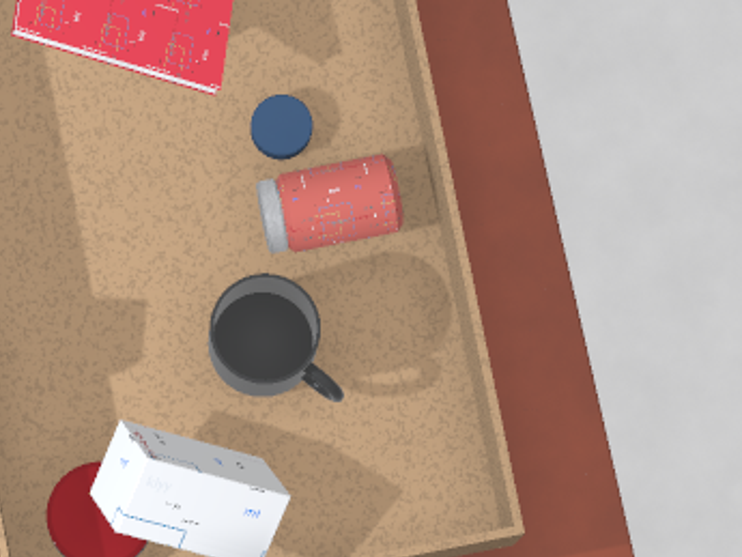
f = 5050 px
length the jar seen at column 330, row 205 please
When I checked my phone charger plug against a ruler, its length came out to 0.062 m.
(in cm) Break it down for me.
Depth ≈ 396.7 cm
Edges: (261, 218), (398, 191)
Span in pixels = √((398 − 261)² + (218 − 191)²) = 140 px
True span = depth × span in pixels ÷ focal length = 396.7 × 140 ÷ 5050 = 11.0 cm
